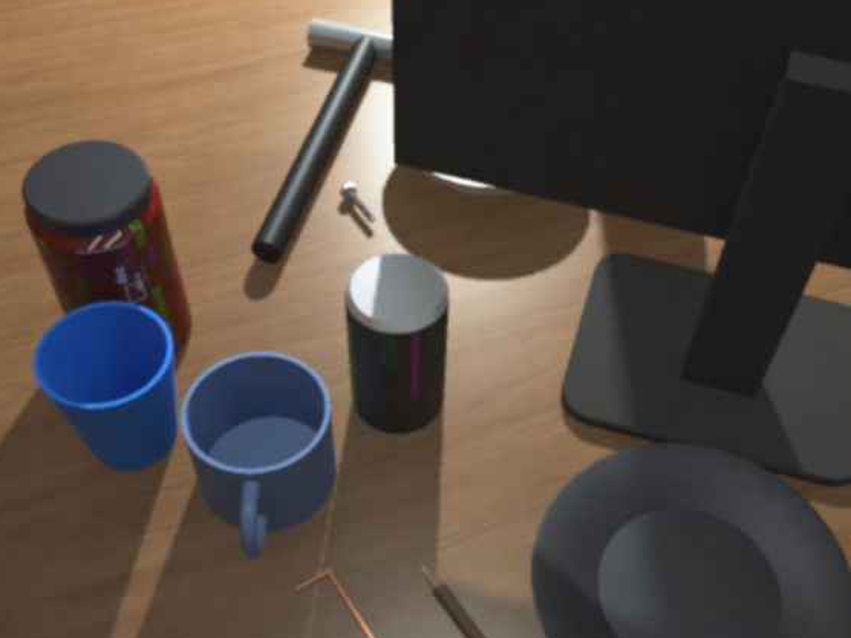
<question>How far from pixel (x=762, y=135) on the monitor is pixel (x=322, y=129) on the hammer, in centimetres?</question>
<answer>41.4 centimeters.</answer>
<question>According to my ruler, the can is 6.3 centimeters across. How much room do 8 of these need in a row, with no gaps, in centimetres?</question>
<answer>50.4 centimeters.</answer>
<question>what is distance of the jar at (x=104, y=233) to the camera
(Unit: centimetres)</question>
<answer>65.2 centimeters.</answer>
